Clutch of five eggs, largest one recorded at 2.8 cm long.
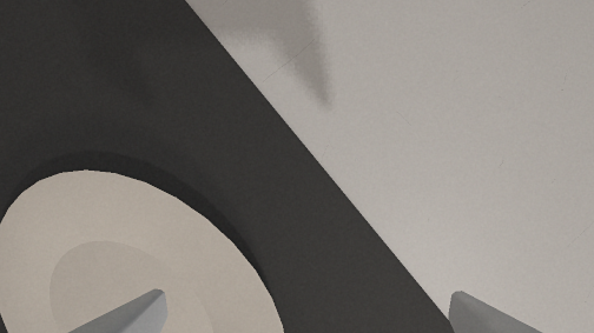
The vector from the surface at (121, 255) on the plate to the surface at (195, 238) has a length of 6 cm.
